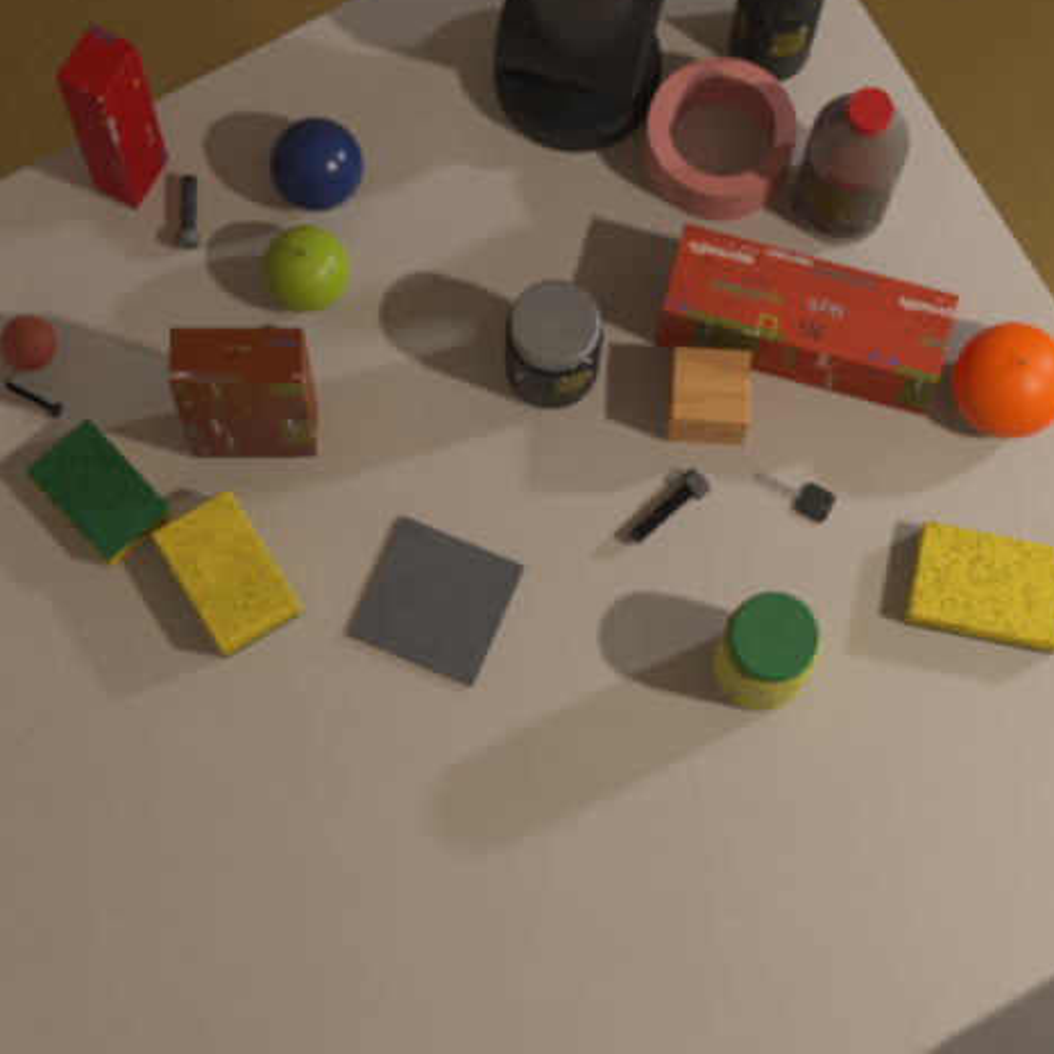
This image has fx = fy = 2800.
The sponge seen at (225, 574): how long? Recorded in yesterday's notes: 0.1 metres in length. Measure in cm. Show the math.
True size = 10.0 cm (given)
Answer: 10.0 cm
